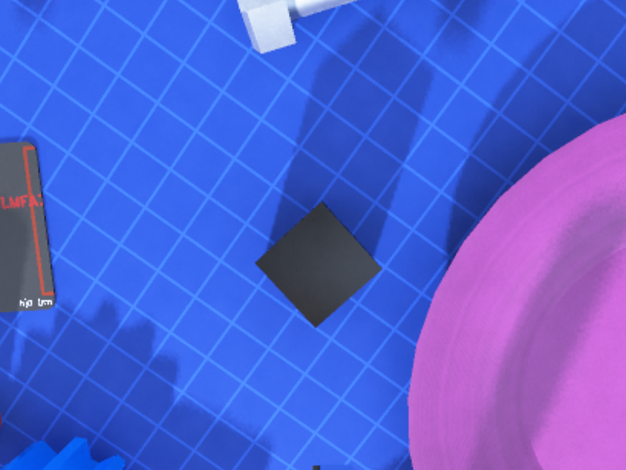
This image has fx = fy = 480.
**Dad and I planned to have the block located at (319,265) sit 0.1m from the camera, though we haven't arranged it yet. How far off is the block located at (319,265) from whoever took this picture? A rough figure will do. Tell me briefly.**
Close to 0.13m.

